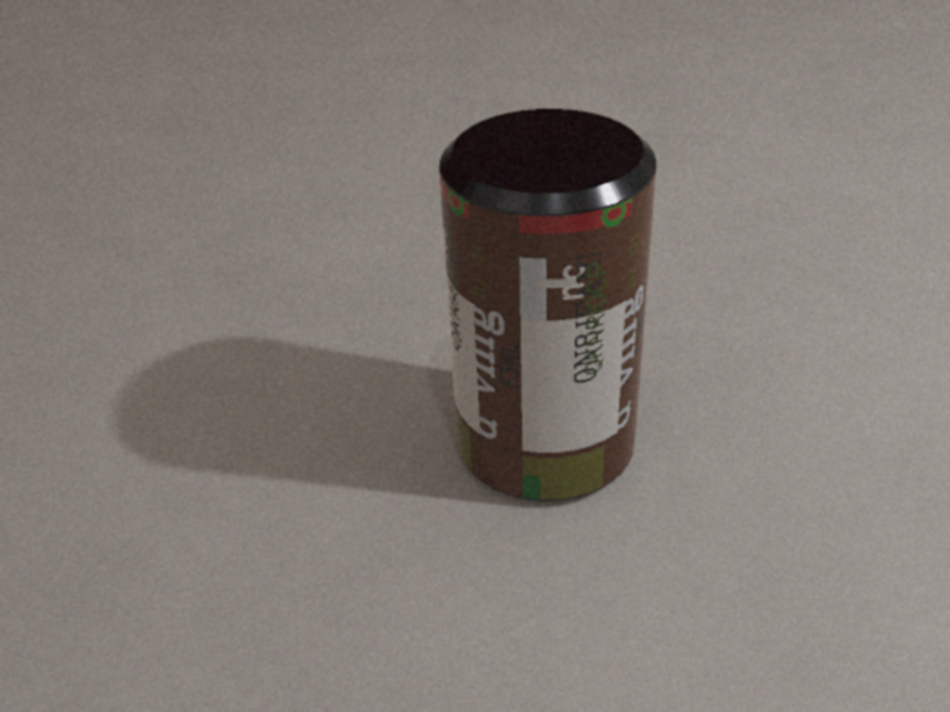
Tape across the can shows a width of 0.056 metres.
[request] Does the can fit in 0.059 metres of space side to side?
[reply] Yes
